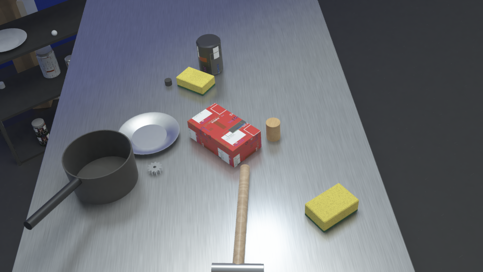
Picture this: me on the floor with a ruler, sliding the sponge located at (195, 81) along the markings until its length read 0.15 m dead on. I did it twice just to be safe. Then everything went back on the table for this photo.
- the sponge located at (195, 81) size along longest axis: 0.15 m
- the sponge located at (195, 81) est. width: 0.1 m
